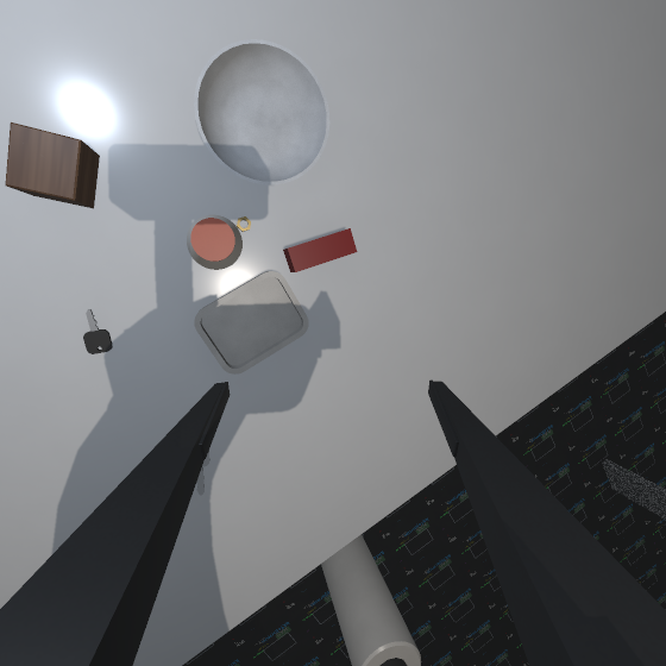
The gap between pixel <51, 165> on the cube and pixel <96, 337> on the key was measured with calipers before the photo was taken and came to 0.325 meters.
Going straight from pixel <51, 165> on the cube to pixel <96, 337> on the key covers 0.325 meters.
